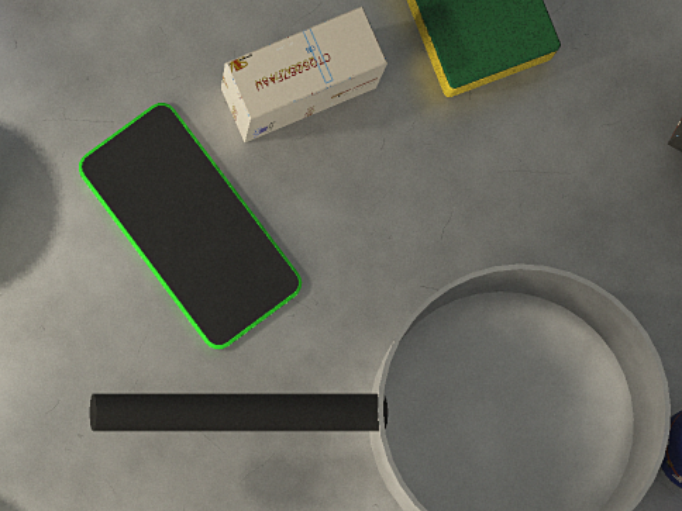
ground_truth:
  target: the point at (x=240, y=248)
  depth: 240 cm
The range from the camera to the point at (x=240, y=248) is 240 cm.
